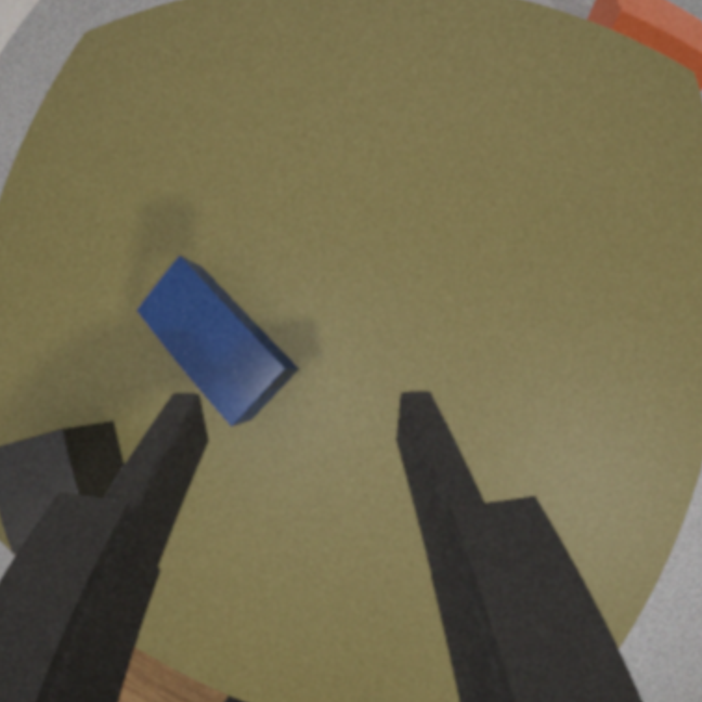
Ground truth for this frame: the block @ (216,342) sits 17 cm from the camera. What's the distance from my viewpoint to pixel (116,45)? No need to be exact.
23 cm
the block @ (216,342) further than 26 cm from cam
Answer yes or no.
No
